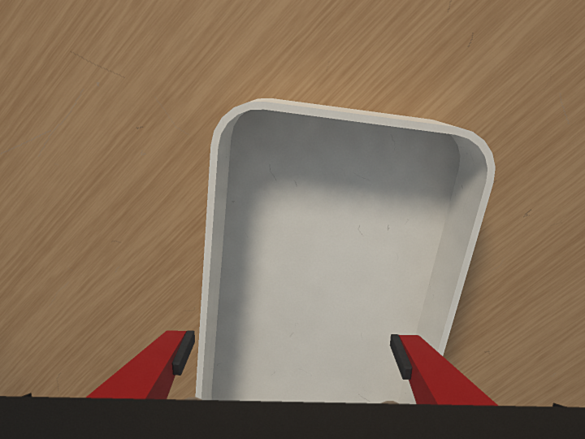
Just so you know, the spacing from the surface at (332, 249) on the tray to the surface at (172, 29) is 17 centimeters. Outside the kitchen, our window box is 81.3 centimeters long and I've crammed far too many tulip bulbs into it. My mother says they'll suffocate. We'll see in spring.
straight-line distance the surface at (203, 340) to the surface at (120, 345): 9.7 centimeters.
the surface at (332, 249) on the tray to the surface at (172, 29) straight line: 17 centimeters.
